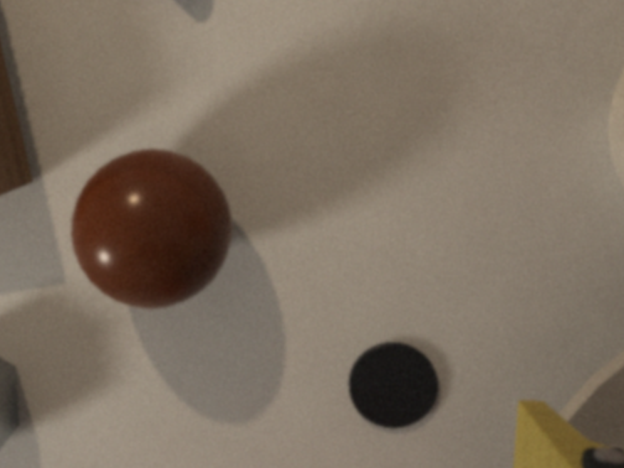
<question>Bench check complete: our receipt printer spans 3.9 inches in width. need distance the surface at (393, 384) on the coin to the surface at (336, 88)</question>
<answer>3.3 inches.</answer>
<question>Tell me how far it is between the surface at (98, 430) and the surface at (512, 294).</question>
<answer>4.9 inches.</answer>
